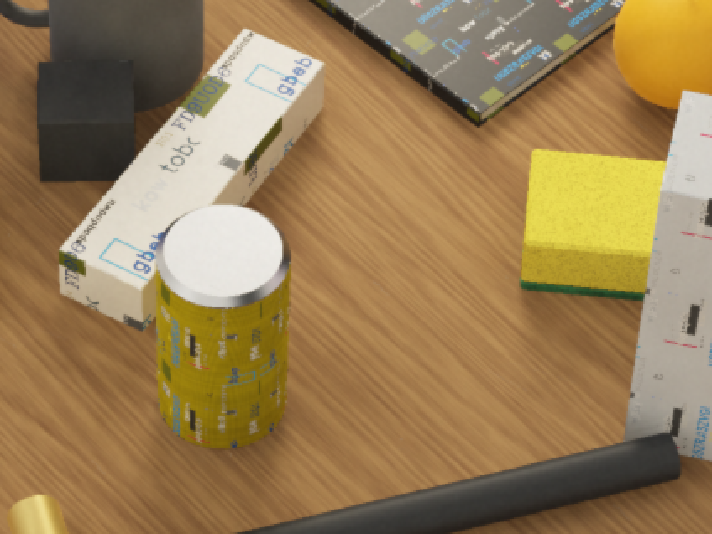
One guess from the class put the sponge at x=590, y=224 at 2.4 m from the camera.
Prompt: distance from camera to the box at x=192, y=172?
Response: 1.89 m

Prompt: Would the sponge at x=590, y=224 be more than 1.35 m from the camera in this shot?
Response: yes

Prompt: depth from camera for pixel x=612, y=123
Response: 1.97 m

